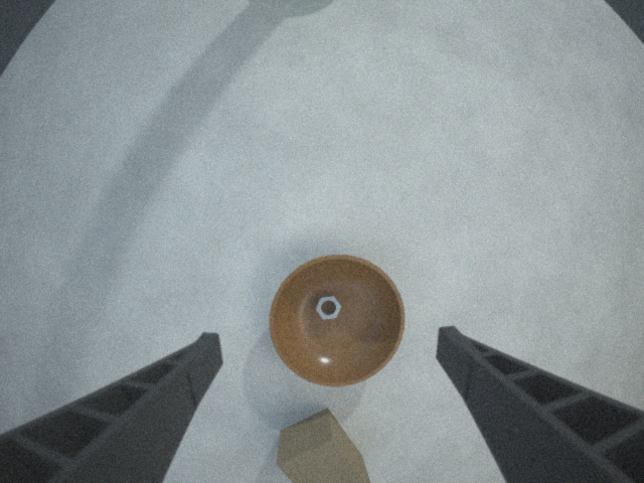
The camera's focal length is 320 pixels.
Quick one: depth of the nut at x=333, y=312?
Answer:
22.7 centimeters
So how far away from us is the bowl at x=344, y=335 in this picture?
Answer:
23.2 centimeters
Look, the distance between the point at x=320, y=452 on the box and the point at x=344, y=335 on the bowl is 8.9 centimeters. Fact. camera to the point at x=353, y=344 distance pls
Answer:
23.1 centimeters
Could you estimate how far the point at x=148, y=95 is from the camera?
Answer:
23.4 centimeters
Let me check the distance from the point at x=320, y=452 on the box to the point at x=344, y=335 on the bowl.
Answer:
8.9 centimeters
